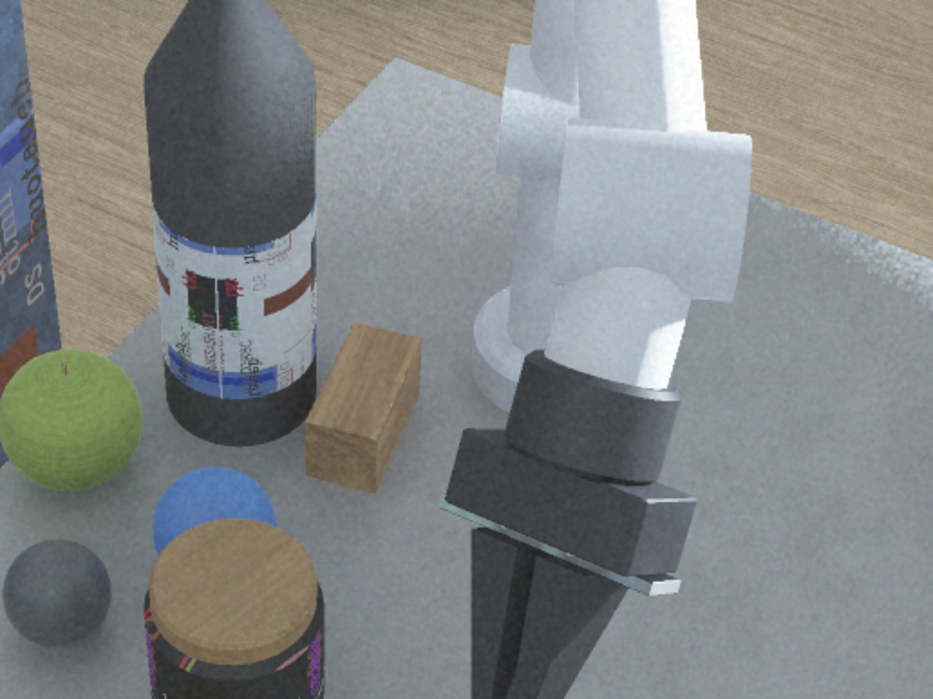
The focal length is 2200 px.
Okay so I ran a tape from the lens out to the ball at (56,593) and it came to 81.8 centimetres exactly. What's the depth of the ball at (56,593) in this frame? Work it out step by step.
Depth = 81.8 cm (your figure)
So the depth is 81.8 cm.
